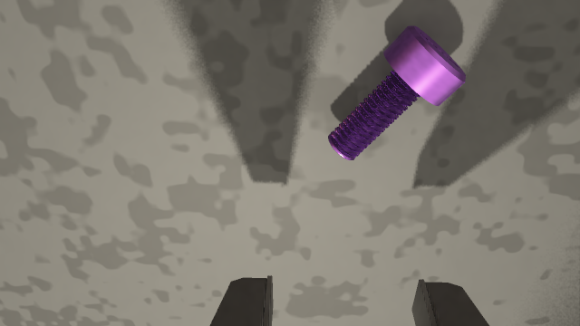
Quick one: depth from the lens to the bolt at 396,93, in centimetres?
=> 8.6
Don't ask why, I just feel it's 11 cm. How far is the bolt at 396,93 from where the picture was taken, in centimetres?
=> 8.6
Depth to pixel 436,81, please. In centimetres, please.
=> 7.9
